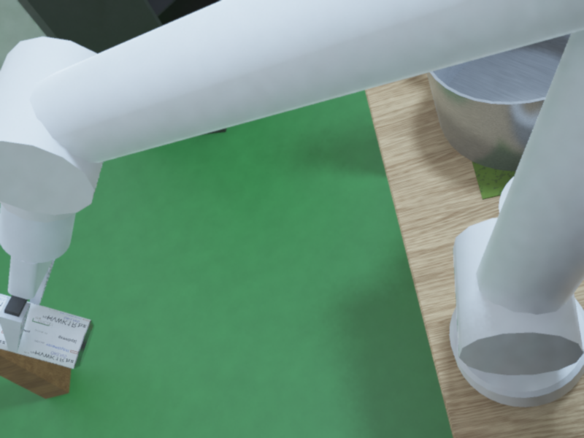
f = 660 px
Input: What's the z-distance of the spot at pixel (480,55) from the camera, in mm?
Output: 314 mm
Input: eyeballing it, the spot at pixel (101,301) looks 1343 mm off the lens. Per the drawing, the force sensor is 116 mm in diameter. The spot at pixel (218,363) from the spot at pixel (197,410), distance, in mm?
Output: 123 mm
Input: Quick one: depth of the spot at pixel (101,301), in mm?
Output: 1892 mm
